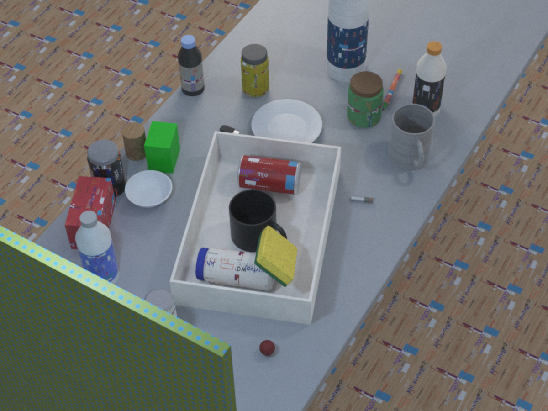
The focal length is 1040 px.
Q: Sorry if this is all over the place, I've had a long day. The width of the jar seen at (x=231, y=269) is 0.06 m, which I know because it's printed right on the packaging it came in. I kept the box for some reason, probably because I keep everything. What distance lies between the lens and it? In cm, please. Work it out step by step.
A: Real span ~ 6.0 cm, as given
Edges: (233, 286), (238, 250)
Span in pixels = sqrt((238 - 233)**2 + (286 - 250)**2) = 36 px
Distance = focal length * real span / span in pixels = 1040 * 6.0 / 36 = 173.3 cm
